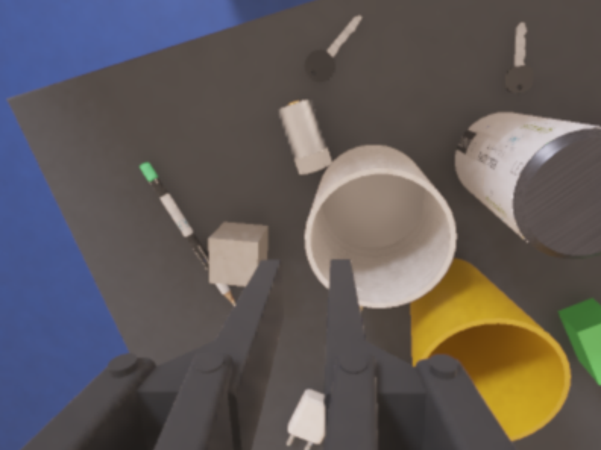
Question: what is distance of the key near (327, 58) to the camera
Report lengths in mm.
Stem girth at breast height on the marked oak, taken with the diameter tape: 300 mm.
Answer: 280 mm.

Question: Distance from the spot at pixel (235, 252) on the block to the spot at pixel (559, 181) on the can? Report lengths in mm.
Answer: 217 mm.

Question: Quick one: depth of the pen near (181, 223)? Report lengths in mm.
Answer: 334 mm.

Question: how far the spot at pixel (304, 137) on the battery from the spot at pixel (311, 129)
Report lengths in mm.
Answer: 8 mm.

